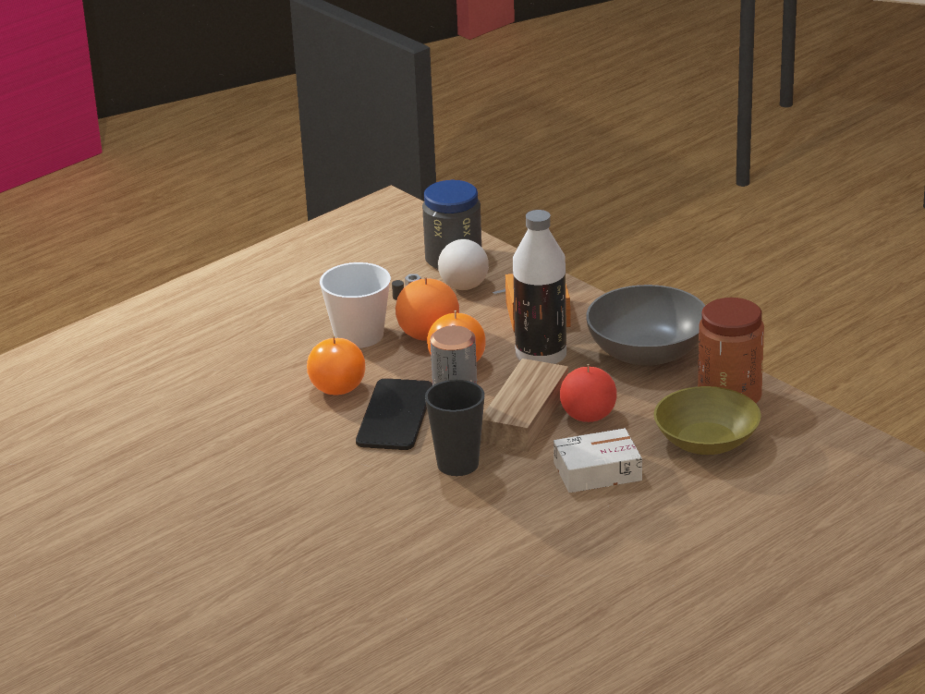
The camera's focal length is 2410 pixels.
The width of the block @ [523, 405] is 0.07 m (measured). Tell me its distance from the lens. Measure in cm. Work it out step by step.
Physical span ≈ 7.0 cm (from the question)
Opposite edges: (501, 389), (548, 420)
Span in the image = sqrt((548 - 501)^2 + (420 - 389)^2) = 56 px
Distance = focal length * physical span / span in the image = 2410 * 7.0 / 56 = 301.2 cm
